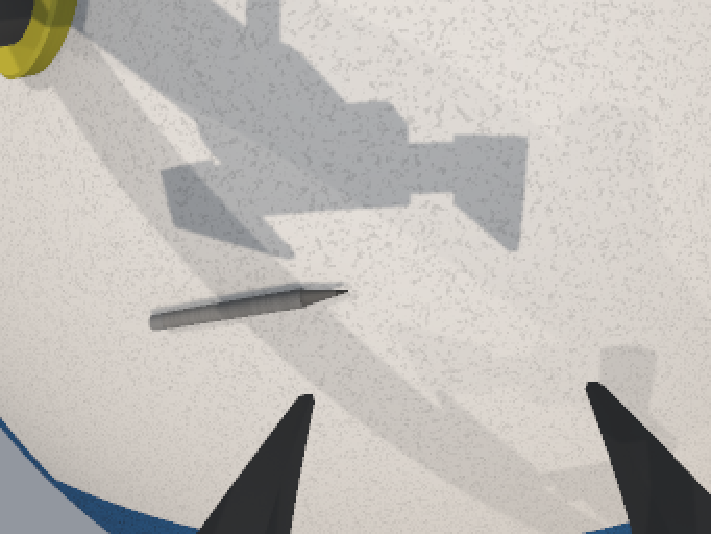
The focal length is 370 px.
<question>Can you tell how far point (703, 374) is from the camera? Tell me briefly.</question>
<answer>Close to 19.9 centimetres.</answer>
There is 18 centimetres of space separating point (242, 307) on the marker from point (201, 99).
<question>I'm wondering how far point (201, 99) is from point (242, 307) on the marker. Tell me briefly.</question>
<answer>The answer is 18 centimetres.</answer>
